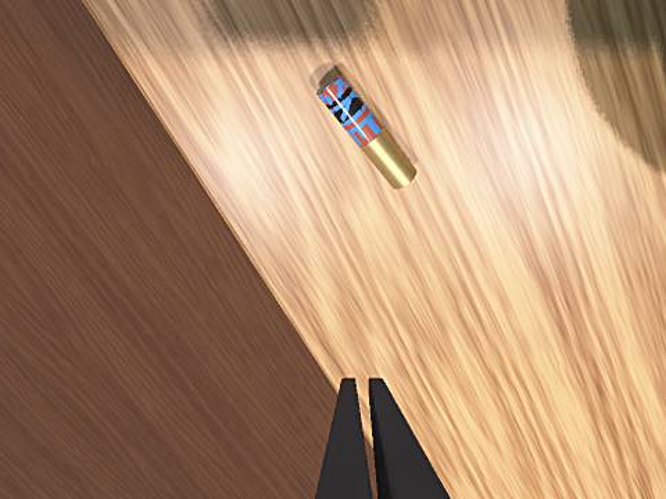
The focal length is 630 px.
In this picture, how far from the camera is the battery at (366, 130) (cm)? 21.1 cm.
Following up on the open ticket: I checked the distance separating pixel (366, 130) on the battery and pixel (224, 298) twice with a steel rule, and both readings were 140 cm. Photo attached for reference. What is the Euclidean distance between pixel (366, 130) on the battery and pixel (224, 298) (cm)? 140 cm.
